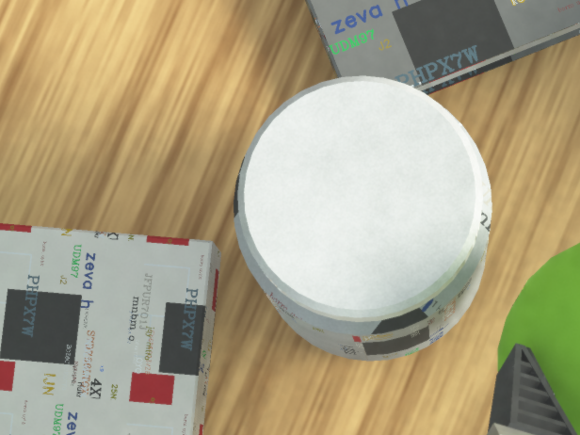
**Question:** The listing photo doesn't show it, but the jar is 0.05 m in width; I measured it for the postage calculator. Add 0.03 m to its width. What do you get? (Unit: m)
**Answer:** 0.08

